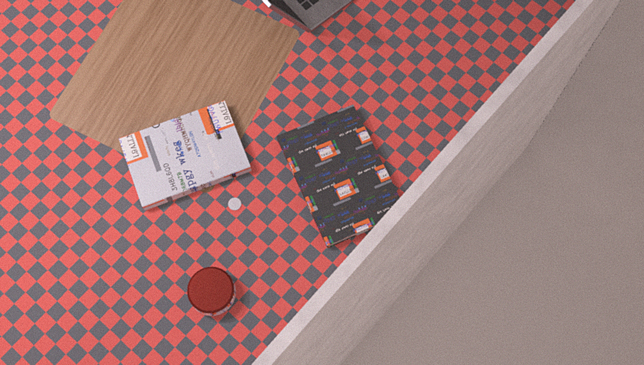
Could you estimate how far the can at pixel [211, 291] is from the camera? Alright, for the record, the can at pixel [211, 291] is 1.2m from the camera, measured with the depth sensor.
You said it's 1.2m.
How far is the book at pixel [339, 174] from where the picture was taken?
1.3m.
